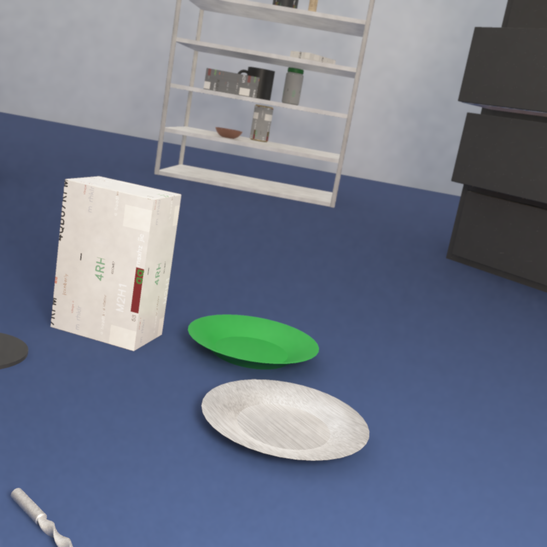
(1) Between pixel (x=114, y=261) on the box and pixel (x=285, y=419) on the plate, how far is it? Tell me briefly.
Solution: Straight line: 24.8 centimeters.
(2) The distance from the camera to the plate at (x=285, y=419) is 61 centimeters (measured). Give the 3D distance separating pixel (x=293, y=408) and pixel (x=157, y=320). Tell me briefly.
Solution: 20.5 centimeters
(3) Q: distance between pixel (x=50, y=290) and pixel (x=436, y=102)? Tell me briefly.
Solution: 285 centimeters
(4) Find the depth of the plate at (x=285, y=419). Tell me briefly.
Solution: Using the given value, 61 centimeters.
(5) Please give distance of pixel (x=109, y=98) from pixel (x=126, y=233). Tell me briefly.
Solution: 304.4 centimeters
